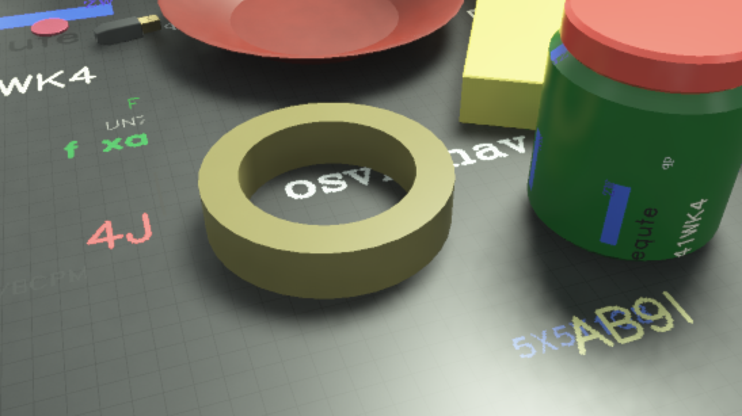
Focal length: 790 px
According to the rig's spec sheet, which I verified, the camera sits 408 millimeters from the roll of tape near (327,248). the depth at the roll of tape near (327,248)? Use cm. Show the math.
Depth = 40.8 cm (from the question)
Answer: 40.8 cm
